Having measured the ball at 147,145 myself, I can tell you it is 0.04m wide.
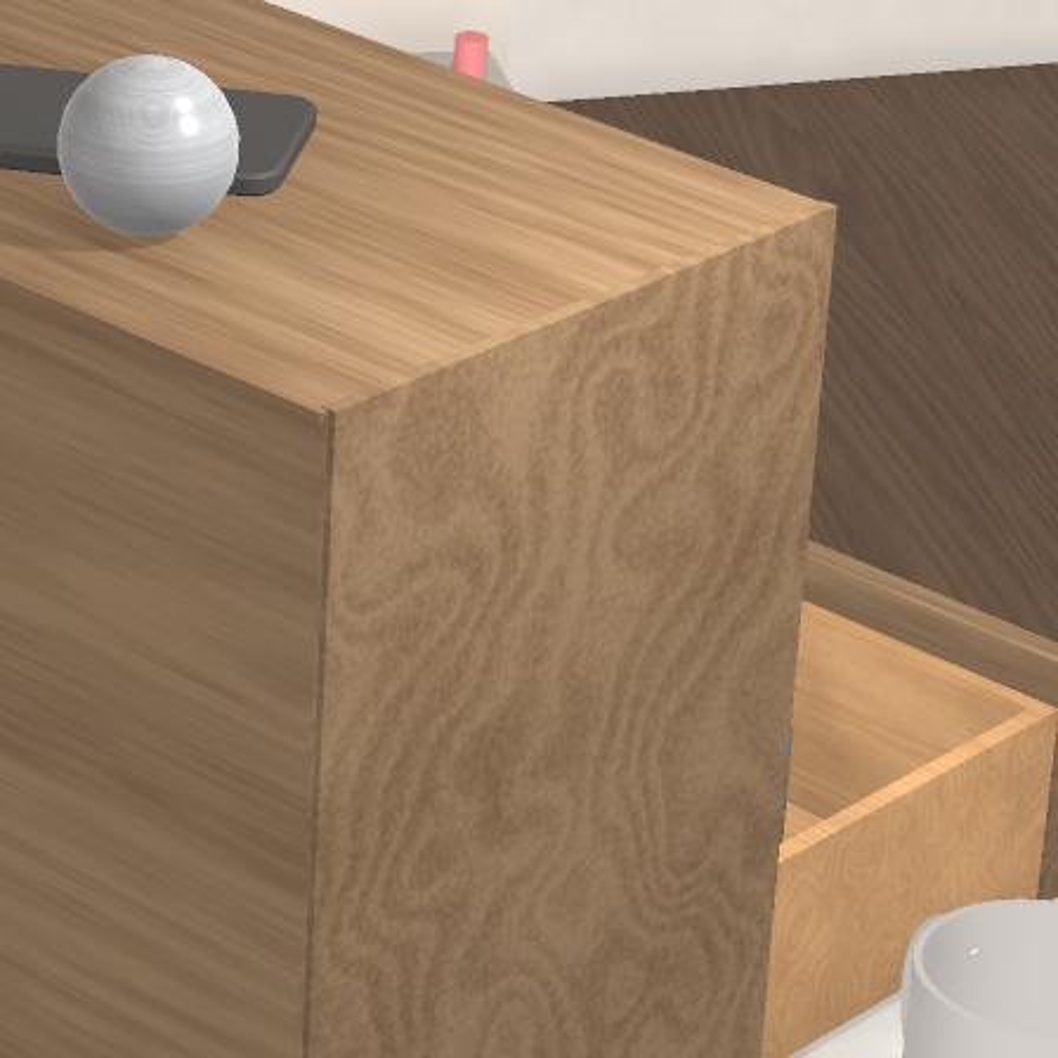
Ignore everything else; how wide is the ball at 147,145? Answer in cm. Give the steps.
True size ≈ 4.0 cm (from the question)
Answer: 4.0 cm
